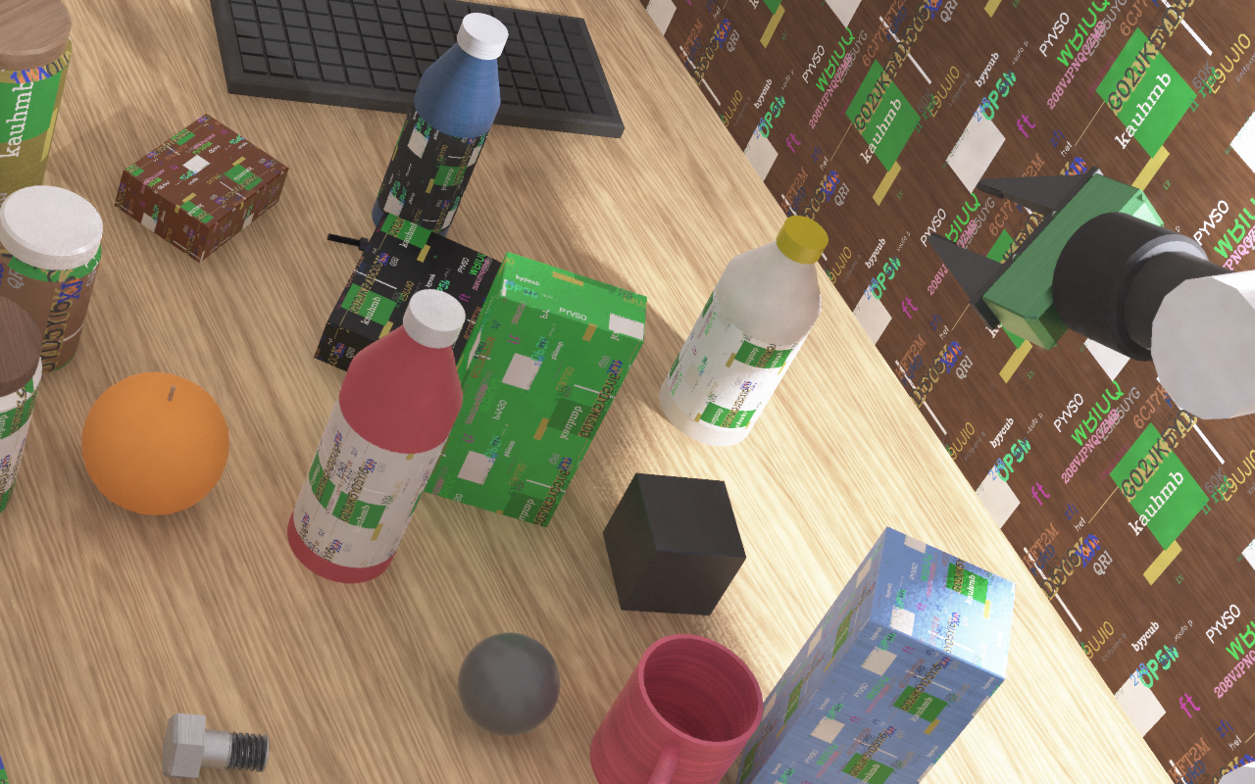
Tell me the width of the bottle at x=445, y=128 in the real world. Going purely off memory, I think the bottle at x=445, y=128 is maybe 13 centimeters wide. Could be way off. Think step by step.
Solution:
Depth ≈ 132.8 cm
Edge pixels: (408, 111), (484, 140)
Apparent span = √((484 - 408)² + (140 - 111)²) = 81 px
Focal length ≈ 2060 px
Physical span = depth × apparent span / focal length = 132.8 × 81 / 2060 = 5.2 cm
